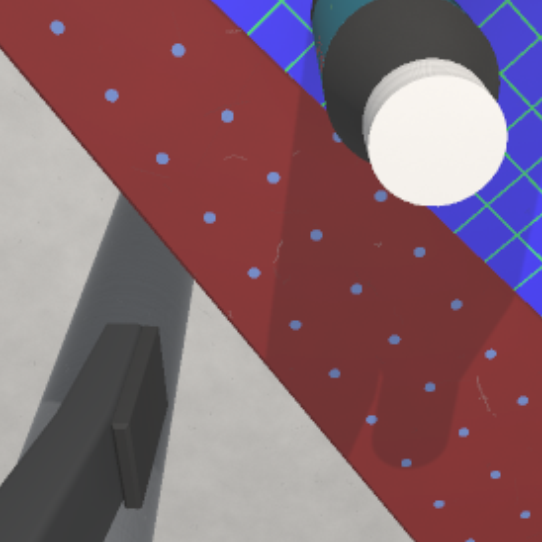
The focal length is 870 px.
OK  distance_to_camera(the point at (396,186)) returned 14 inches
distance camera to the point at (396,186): 14 inches
